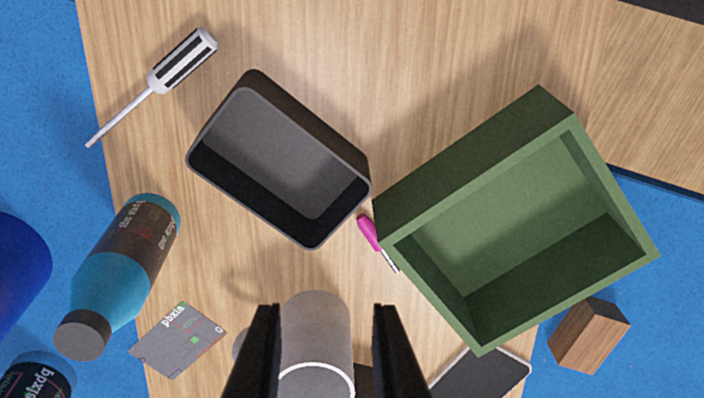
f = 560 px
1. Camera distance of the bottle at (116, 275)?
About 355 mm.
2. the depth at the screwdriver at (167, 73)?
About 392 mm.
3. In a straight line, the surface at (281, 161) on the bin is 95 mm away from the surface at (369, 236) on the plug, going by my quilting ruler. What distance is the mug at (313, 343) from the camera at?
About 435 mm.
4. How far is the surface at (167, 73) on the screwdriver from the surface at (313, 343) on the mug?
About 229 mm.
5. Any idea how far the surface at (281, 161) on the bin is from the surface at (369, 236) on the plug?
95 mm.
